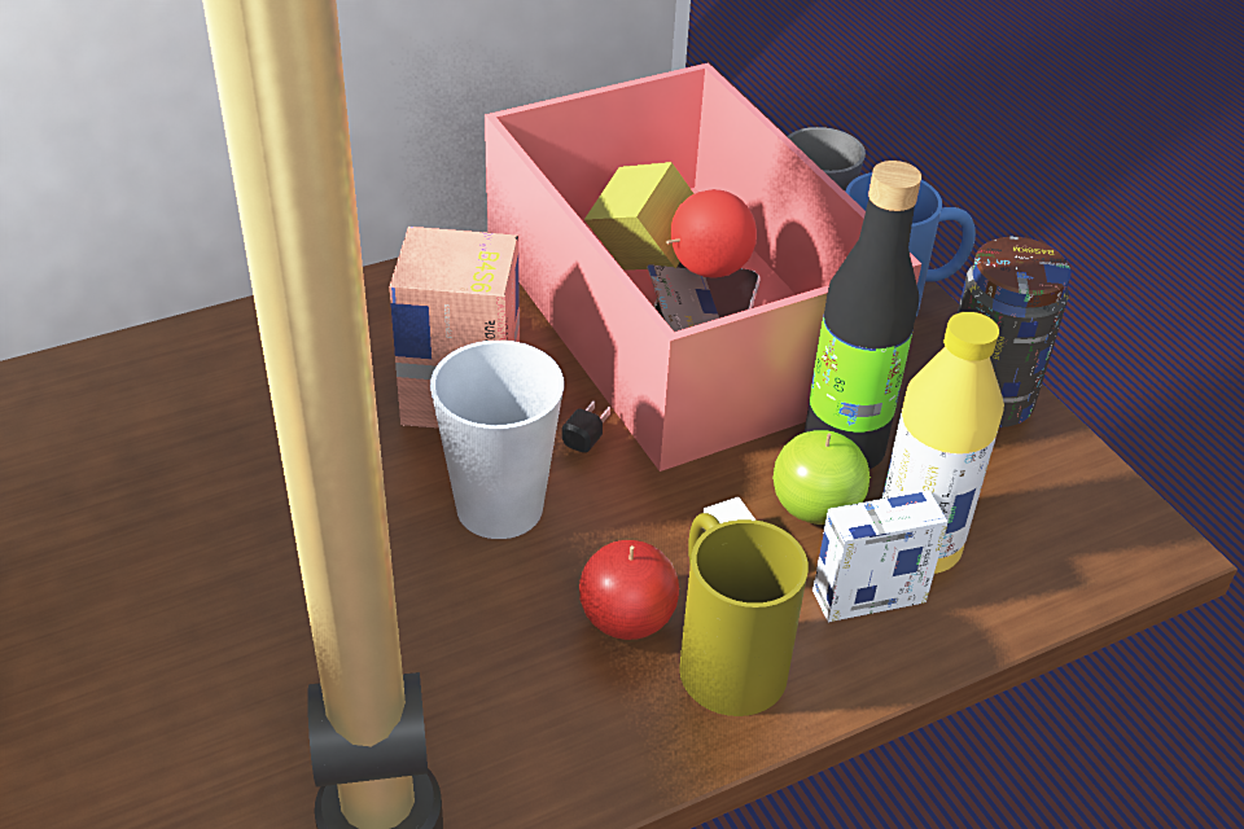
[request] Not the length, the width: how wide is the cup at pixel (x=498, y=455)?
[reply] about 7.2cm
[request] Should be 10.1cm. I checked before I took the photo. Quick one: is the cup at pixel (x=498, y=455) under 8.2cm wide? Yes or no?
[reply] no
